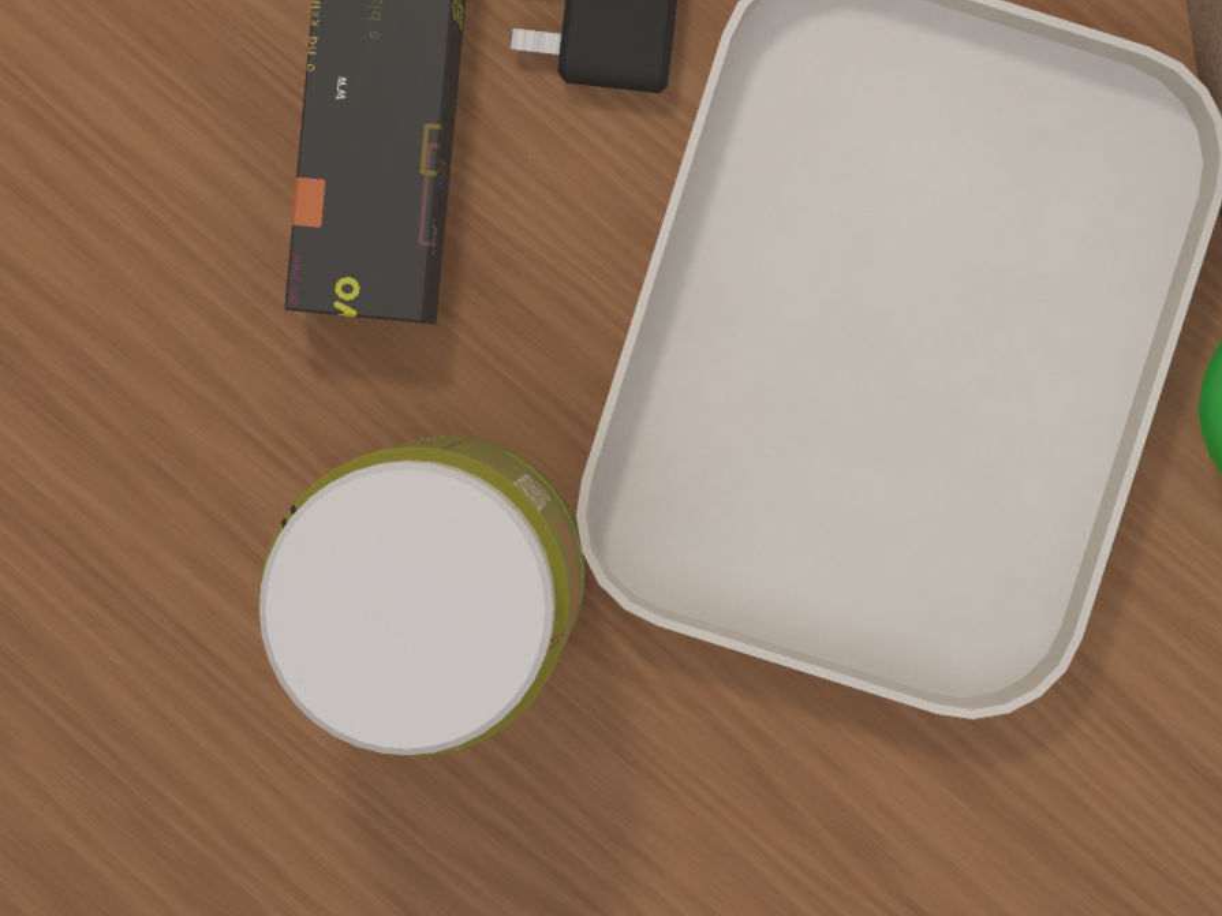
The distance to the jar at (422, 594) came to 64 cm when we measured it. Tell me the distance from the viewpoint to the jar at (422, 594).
64 cm
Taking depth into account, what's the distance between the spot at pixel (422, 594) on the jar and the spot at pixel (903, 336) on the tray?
19.3 cm
